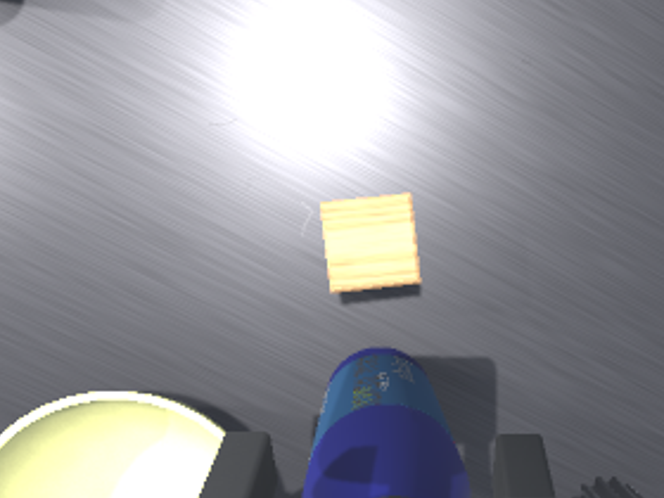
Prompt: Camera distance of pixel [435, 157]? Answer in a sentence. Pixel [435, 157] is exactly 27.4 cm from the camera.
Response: The depth of pixel [435, 157] is 27.4 cm.

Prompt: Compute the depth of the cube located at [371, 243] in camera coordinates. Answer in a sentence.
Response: Along the camera's viewing axis, the cube located at [371, 243] is 24.1 cm out.

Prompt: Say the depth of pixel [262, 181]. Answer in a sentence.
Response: The distance between the lens and pixel [262, 181] is 27.9 cm.

